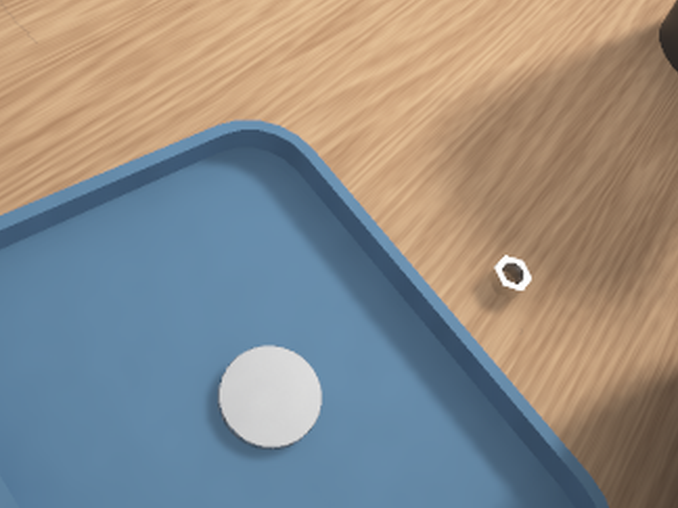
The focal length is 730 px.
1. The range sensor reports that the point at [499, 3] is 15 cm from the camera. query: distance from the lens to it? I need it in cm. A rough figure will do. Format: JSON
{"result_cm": 15}
